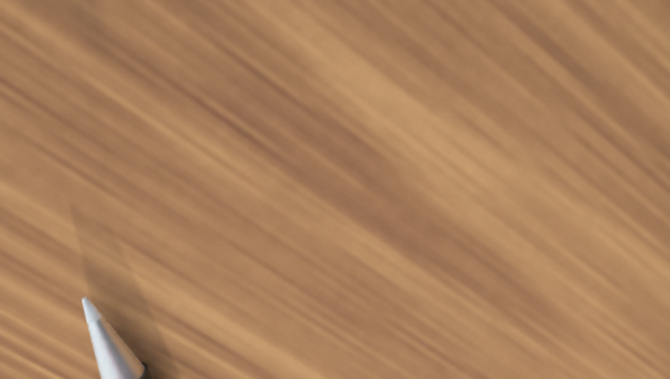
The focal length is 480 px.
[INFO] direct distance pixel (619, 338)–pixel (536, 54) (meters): 0.094
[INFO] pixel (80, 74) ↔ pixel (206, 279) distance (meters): 0.065
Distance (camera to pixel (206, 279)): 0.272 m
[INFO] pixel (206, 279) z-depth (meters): 0.272
